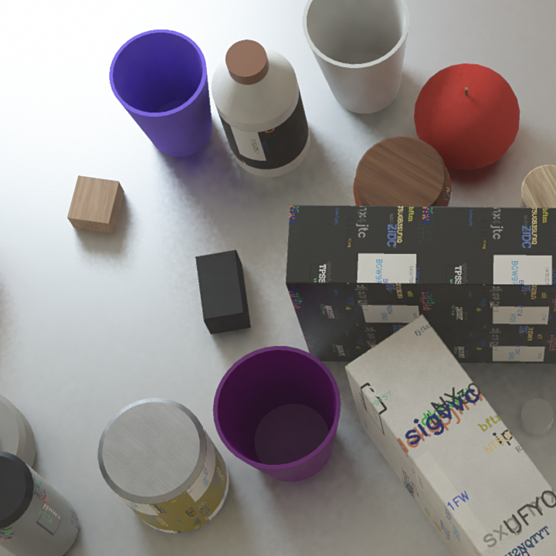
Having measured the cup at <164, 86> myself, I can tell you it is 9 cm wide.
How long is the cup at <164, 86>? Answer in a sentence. The span of the cup at <164, 86> along its longest direction is 13 cm.
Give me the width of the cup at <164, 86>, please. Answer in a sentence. Measured across, the cup at <164, 86> comes to 9 cm.
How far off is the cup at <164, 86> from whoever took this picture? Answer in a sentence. The cup at <164, 86> is at a depth of 161 cm.
